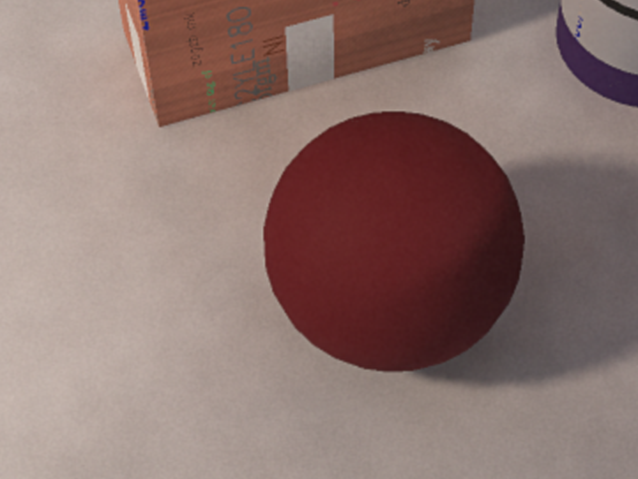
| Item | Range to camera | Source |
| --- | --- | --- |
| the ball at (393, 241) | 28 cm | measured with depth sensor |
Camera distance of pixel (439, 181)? That's 28.4 cm.
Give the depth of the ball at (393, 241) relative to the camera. Depth: 28 cm.
